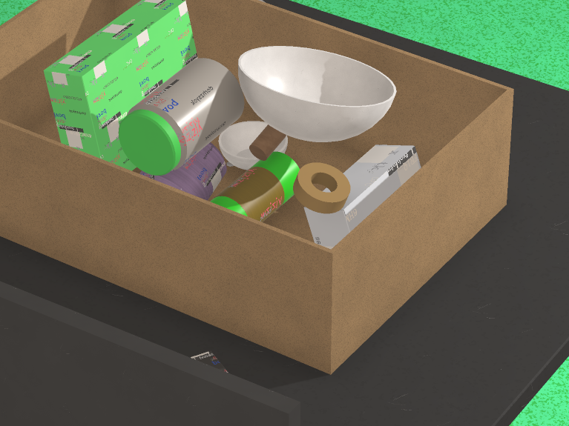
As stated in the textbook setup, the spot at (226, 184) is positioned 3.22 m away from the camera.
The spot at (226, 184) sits 3.22 m from the camera.
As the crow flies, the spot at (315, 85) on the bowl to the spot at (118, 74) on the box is 0.24 m.
